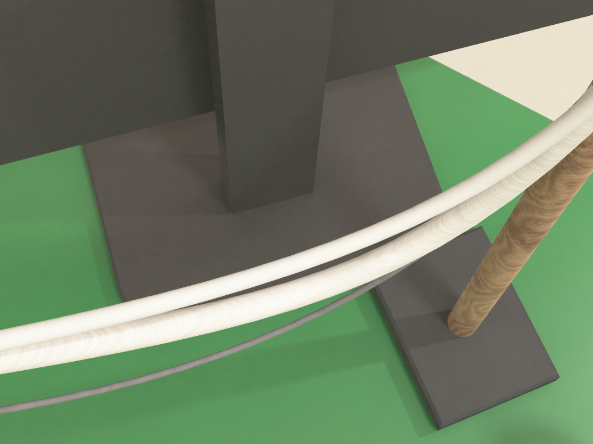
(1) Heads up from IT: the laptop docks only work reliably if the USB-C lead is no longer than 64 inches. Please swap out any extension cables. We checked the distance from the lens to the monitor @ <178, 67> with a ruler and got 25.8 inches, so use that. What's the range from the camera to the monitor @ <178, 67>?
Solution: 25.8 inches
